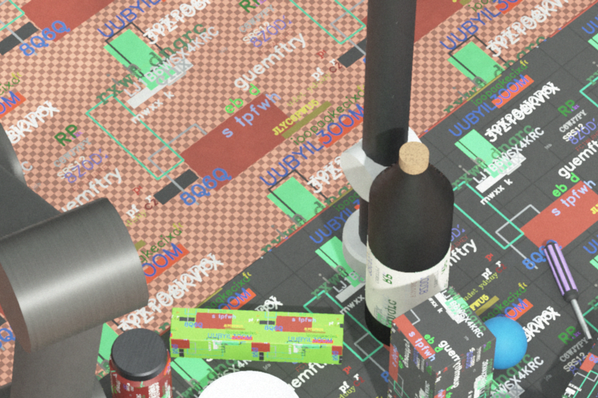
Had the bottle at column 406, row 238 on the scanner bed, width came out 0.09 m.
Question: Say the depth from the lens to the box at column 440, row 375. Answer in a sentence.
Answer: The box at column 440, row 375 has a depth from the camera of 3.3 m.

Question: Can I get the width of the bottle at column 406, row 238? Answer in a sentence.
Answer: The width of the bottle at column 406, row 238 is 0.09 m.

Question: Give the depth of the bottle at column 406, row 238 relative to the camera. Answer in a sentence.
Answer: The camera sees the bottle at column 406, row 238 at a depth of 3.35 m.

